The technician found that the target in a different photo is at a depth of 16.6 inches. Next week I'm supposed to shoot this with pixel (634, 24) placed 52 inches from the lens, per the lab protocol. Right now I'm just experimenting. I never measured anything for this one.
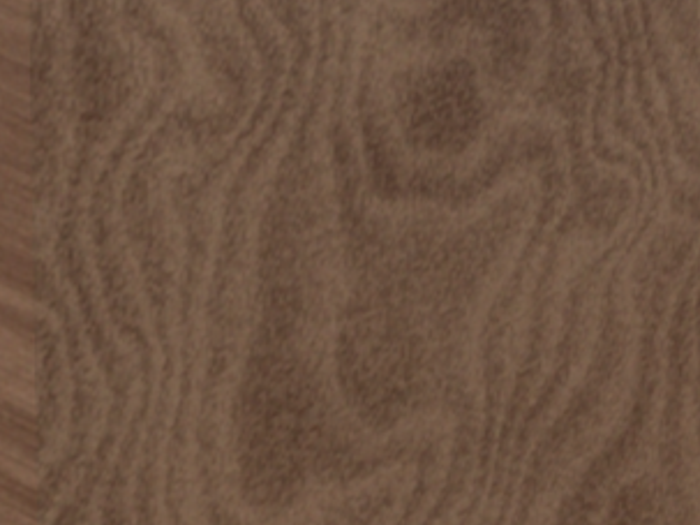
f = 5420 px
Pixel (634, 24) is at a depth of 37.4 inches.
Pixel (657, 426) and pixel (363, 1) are 5.6 inches apart.
